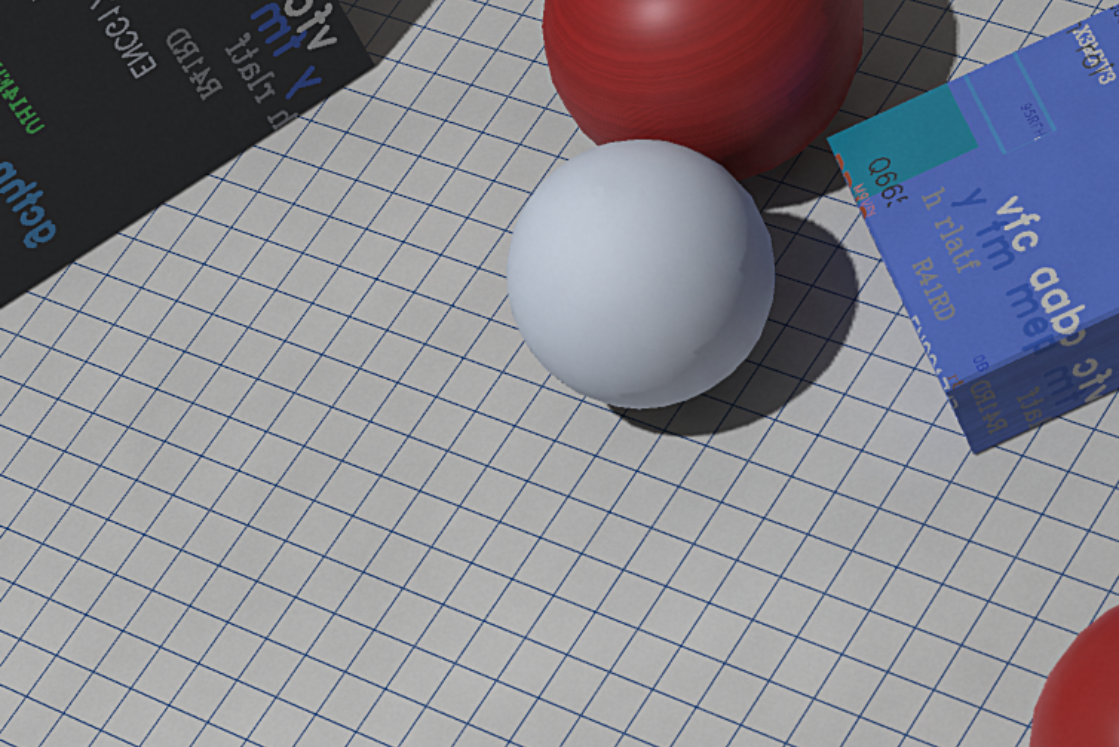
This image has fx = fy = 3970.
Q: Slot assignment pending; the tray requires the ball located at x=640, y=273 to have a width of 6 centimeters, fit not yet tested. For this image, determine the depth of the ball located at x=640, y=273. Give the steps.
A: Actual size ≈ 5.6 cm
Edges: (546, 179), (736, 369)
Size in pixels = √((736 − 546)² + (369 − 179)²) = 269 px
Distance = focal length × actual size ÷ size in pixels = 3970 × 5.6 ÷ 269 = 82.6 cm
